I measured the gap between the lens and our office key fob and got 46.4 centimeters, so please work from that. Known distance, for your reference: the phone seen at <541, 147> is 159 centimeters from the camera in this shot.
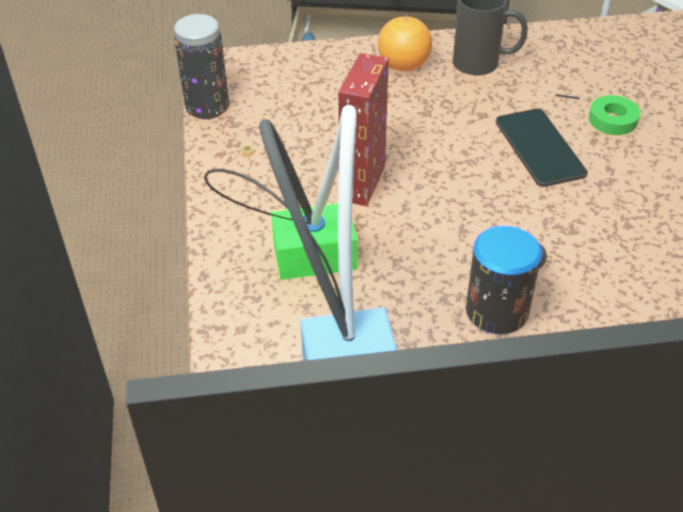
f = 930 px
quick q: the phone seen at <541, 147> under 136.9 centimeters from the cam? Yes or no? No.
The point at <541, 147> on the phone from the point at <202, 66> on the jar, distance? 59.6 centimeters.
